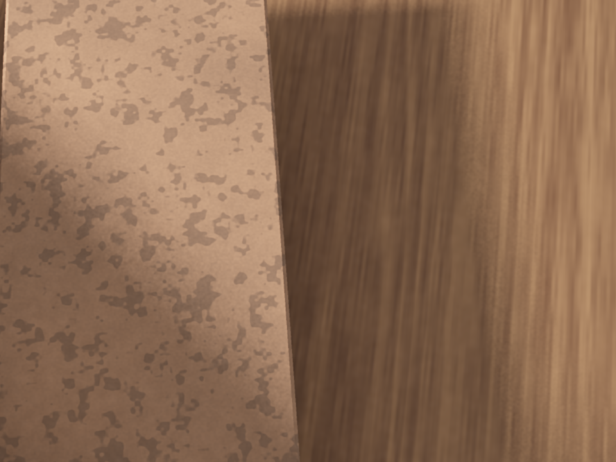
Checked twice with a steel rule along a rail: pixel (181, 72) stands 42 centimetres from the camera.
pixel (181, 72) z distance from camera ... 42 centimetres
